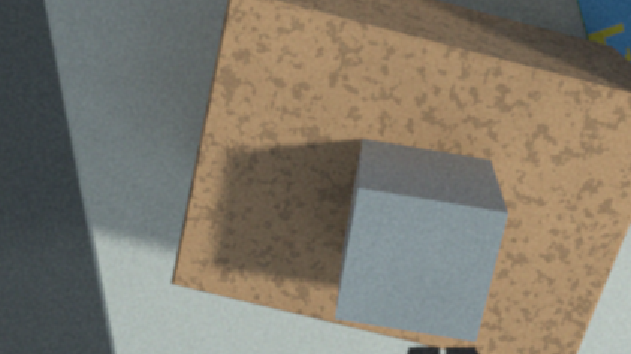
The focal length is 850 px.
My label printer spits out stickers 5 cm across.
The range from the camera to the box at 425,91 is 16.5 cm.
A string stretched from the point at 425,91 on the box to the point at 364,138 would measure 1.6 cm.
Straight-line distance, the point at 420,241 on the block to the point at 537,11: 9.3 cm.
